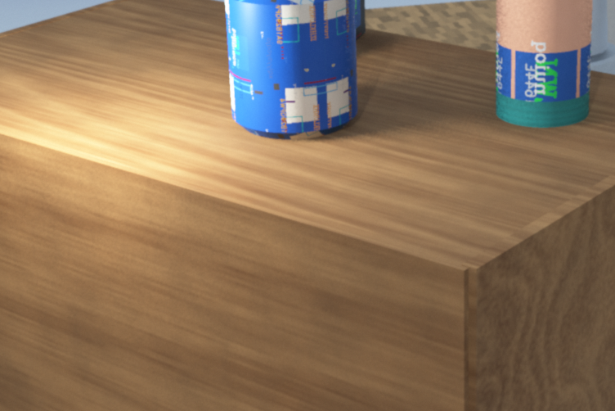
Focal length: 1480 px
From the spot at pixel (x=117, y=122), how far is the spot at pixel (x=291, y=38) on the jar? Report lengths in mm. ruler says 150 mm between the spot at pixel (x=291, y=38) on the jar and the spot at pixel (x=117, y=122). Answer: Using the given value, 150 mm.
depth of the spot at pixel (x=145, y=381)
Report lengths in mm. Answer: Depth: 973 mm.
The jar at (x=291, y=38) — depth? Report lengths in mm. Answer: Depth: 926 mm.
